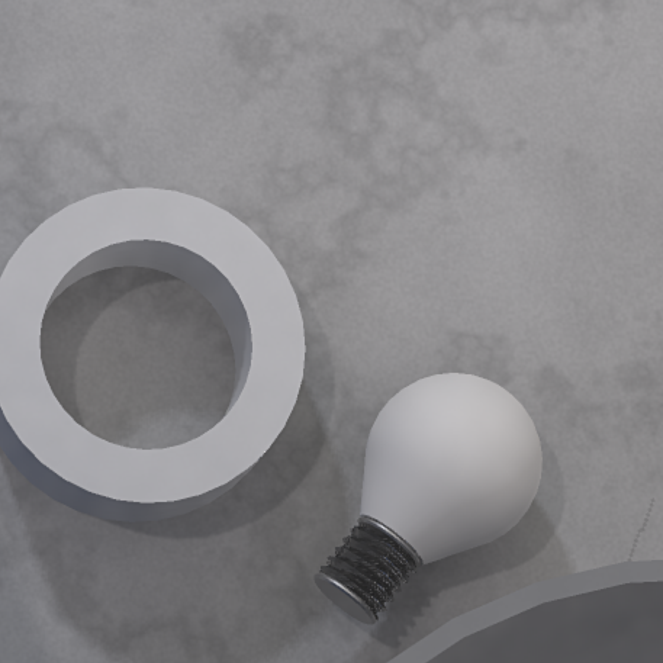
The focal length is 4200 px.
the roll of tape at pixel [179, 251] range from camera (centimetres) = 63.4
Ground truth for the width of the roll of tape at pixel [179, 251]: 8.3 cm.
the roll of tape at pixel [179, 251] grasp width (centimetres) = 8.3
